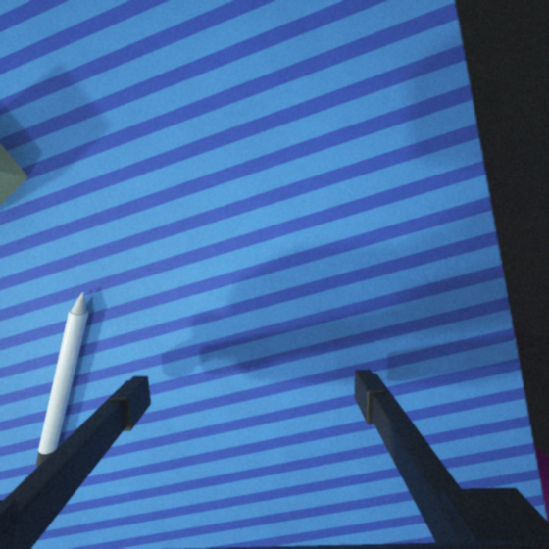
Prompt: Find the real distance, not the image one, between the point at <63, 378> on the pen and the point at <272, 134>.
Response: approximately 18.4 cm

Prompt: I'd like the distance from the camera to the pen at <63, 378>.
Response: approximately 15.4 cm

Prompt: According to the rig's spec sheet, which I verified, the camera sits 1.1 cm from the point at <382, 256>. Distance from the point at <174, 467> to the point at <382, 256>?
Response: approximately 18.4 cm

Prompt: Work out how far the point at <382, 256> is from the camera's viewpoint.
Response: 1.1 cm can't be right. It looks like about 13.7 cm.

